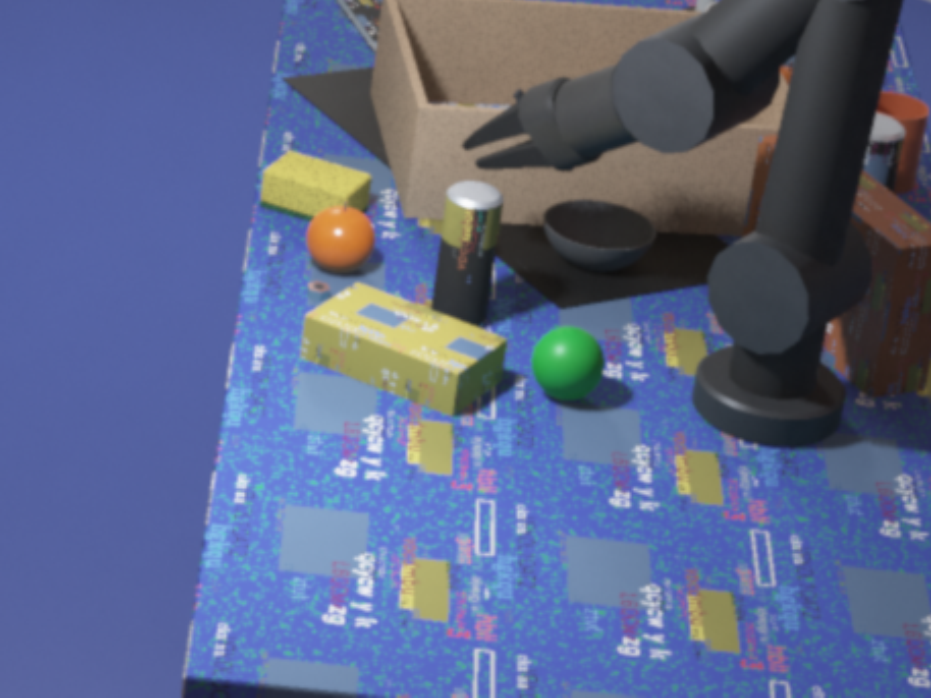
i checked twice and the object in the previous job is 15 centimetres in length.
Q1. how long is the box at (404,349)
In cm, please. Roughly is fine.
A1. 18 centimetres

